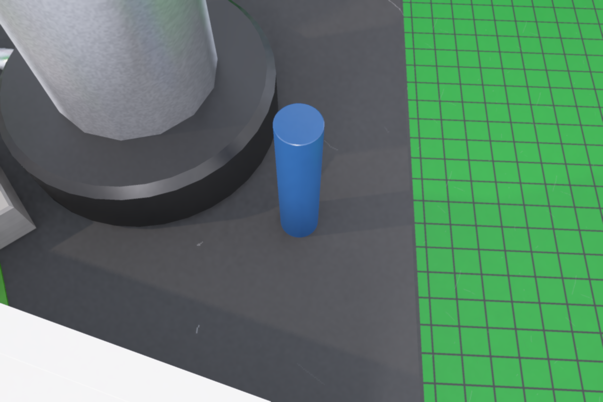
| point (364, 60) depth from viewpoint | 292 millimeters |
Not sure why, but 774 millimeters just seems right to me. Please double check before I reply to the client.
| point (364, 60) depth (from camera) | 292 millimeters |
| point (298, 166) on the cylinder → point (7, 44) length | 211 millimeters |
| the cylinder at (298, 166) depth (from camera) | 187 millimeters |
